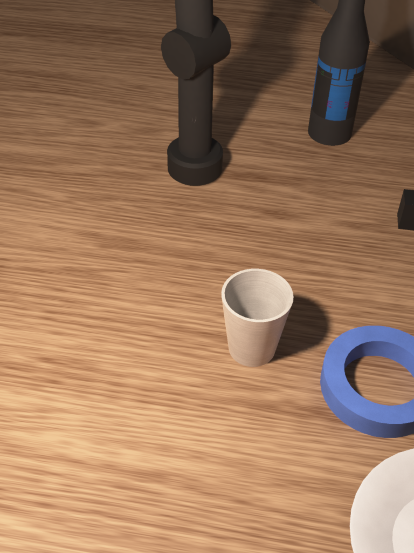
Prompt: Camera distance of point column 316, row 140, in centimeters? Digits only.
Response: 100.7

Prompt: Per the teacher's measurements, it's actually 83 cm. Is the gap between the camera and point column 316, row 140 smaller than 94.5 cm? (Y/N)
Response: Y

